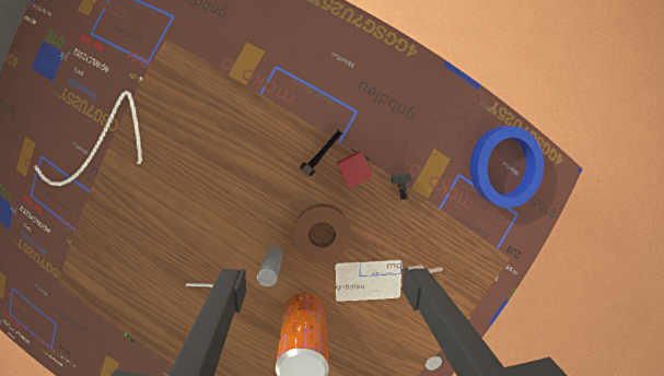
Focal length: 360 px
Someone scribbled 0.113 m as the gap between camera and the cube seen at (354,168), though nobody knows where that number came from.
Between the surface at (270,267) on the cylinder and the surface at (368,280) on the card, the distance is 0.143 m.
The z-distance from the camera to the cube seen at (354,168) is 0.396 m.
